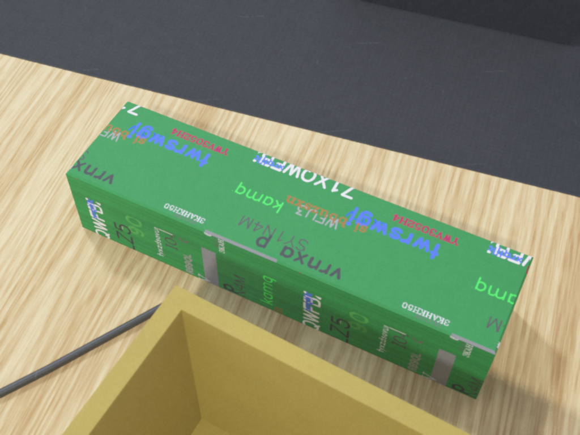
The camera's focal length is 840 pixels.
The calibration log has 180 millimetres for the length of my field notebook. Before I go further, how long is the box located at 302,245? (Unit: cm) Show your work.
Depth: about 31.7 cm
Edge pixels: (89, 146), (505, 328)
Size in the image = sqrt((505 - 89)^2 + (328 - 146)^2) = 454 px
True size = depth * size in the image / focal length = 31.7 * 454 / 840 = 17.1 cm
